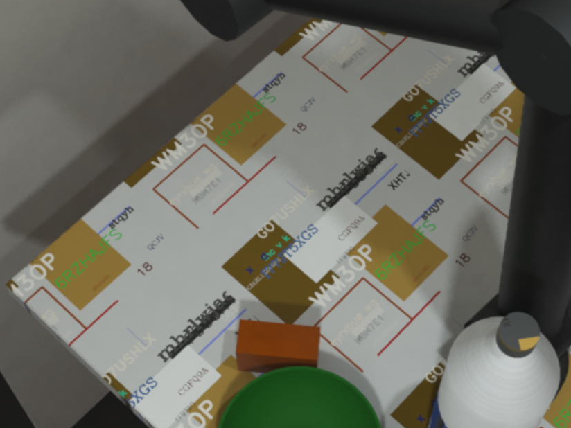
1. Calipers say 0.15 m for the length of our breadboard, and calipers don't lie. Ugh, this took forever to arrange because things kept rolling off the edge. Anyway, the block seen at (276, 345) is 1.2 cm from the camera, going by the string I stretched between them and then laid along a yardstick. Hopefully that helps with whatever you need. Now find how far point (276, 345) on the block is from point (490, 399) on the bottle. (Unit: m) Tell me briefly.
roughly 0.288 m
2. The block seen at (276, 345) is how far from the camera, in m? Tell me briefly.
I think there's been a mix-up: it looks like 1.178 m, not 1.2 cm.
